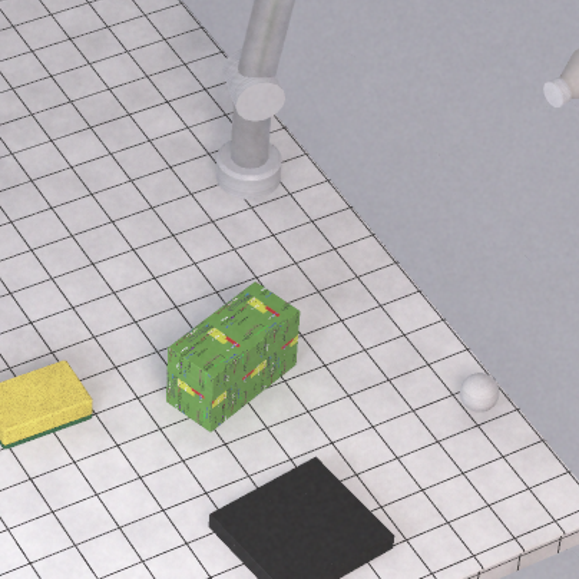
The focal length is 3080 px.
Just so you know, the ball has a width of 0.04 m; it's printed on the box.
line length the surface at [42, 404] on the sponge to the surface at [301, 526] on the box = 0.3 m.
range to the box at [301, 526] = 3.04 m.
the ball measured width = 0.04 m.
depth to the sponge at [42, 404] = 3.12 m.
